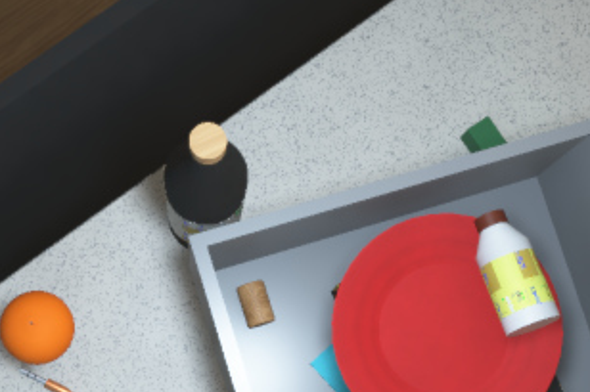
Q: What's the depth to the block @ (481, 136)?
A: About 1.185 metres
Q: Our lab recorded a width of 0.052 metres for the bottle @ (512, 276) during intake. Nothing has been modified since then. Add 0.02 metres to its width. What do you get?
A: 0.072 metres
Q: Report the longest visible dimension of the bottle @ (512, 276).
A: About 0.12 metres
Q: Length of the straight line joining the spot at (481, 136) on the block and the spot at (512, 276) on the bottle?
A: About 0.214 metres
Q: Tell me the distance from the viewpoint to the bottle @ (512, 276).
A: About 1.035 metres
